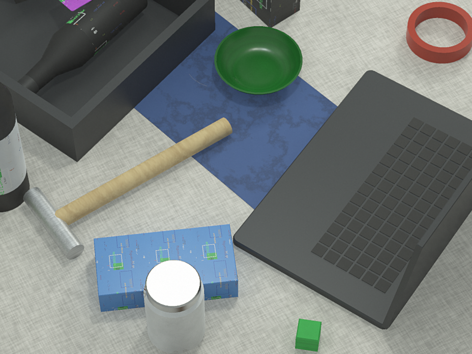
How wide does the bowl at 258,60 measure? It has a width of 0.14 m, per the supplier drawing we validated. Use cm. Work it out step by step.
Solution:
True size ≈ 14.0 cm (as stated)
Answer: 14.0 cm
